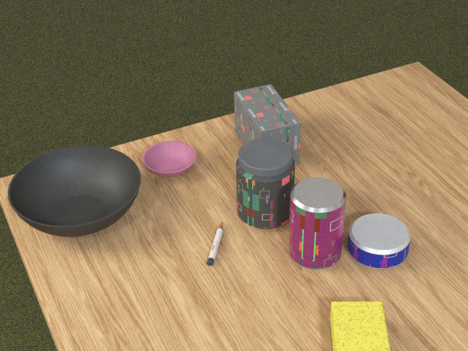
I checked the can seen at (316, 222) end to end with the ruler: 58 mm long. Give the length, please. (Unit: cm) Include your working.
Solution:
True size = 5.8 cm (from the question)
No estimate is needed, so the answer is 5.8 cm.
